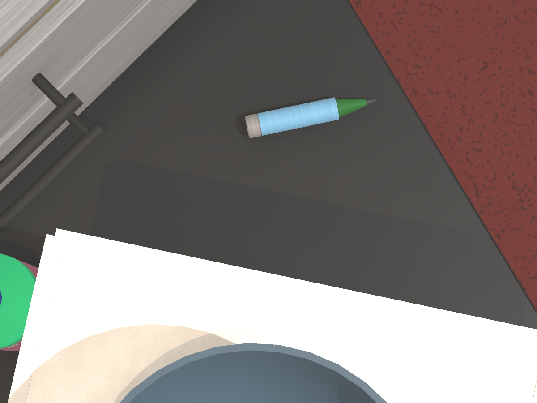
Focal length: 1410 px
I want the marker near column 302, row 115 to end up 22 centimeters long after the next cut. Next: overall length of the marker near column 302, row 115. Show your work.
Depth ≈ 110.9 cm
Edges: (247, 127), (375, 100)
Apparent span = √((375 − 247)² + (127 − 100)²) = 131 px
True span = depth × apparent span ÷ focal length = 110.9 × 131 ÷ 1410 = 10.3 cm
